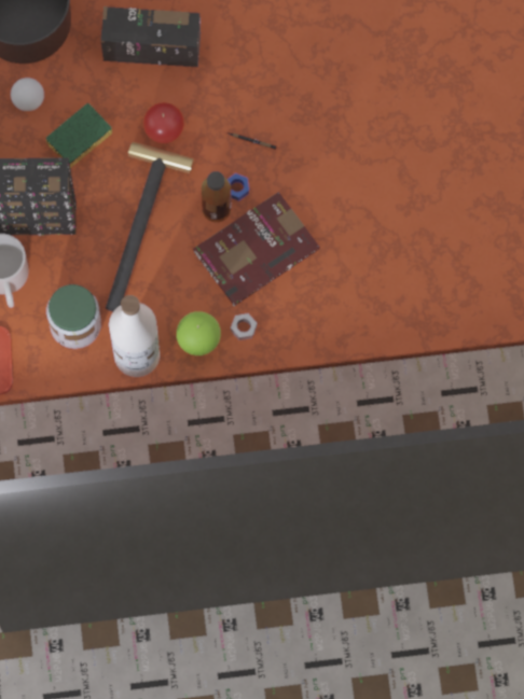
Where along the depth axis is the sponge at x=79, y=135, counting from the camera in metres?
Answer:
about 4.62 m
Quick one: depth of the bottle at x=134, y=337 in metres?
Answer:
about 4.33 m
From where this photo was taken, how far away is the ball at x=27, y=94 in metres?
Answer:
about 4.6 m
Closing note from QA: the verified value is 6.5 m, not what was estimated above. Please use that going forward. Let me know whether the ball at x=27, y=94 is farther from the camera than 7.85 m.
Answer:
no
